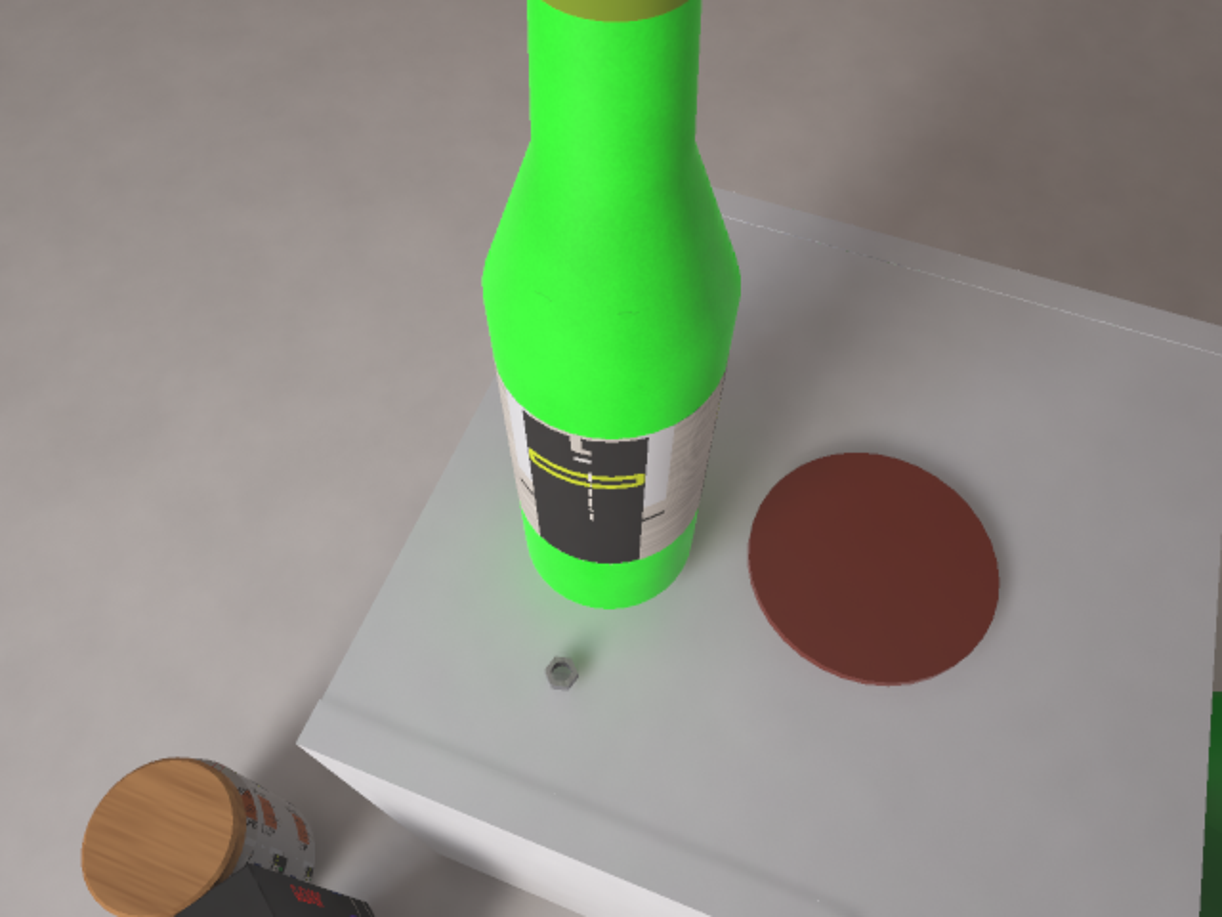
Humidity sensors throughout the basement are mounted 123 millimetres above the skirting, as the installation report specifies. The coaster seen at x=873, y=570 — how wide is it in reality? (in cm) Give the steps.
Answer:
Distance from the camera ~ 32.3 cm
Opposite edges: (759, 512), (988, 627)
Apparent size = sqrt((988 - 759)**2 + (627 - 512)**2) = 256 px
Focal length ~ 920 px
Physical size = distance from the camera * apparent size / focal length = 32.3 * 256 / 920 = 9.0 cm
